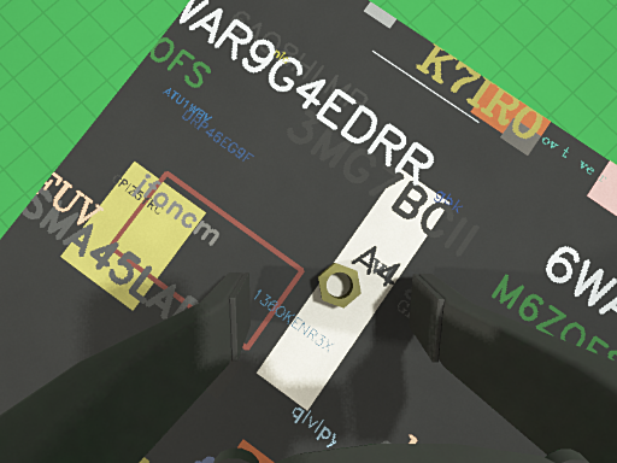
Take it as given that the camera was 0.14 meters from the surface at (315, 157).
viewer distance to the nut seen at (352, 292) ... 0.13 meters
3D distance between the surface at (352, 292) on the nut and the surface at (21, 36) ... 0.19 meters
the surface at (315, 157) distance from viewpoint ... 0.14 meters
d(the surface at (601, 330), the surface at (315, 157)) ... 0.14 meters
